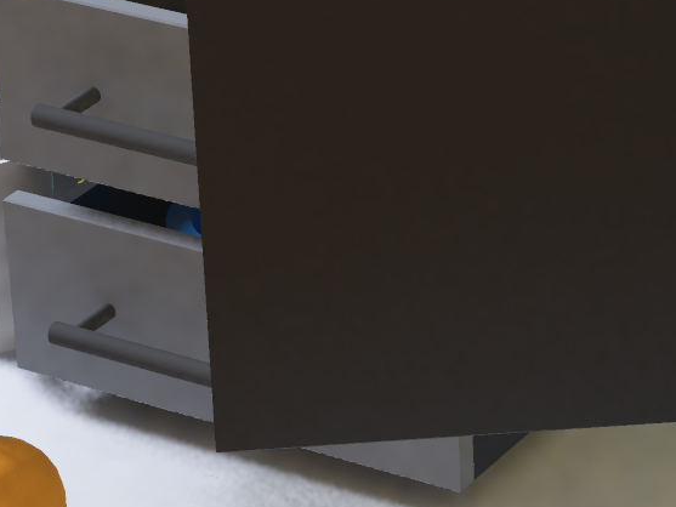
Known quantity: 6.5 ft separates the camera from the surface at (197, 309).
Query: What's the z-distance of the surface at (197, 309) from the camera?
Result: 6.5 ft
